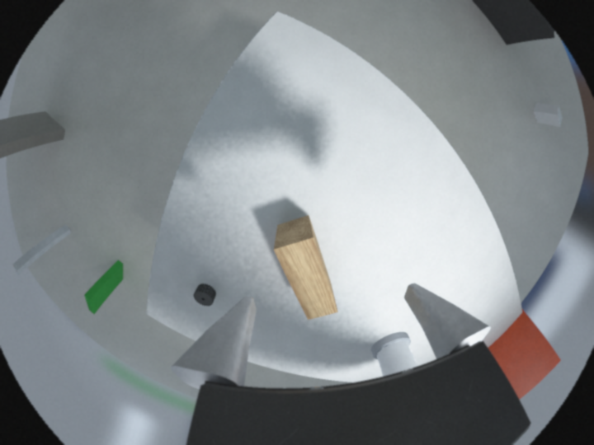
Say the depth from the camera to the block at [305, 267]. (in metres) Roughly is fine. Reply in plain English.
The block at [305, 267] is at a depth of 0.19 m.
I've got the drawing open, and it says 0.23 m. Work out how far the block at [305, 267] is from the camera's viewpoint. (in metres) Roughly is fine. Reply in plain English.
The camera sees the block at [305, 267] at a depth of 0.23 m.
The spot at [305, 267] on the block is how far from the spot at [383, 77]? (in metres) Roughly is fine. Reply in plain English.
The vector from the spot at [305, 267] on the block to the spot at [383, 77] has a length of 0.26 m.
